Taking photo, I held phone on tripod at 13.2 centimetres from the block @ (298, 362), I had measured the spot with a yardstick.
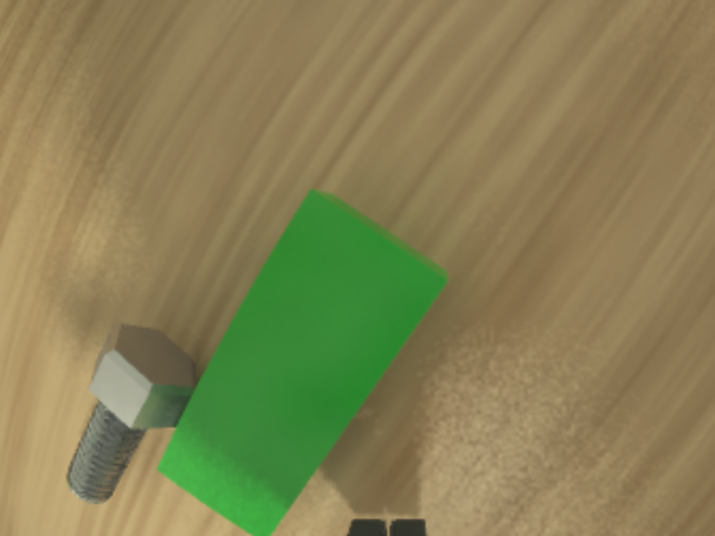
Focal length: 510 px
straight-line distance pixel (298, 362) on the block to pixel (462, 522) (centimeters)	8.2
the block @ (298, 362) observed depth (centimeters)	13.2
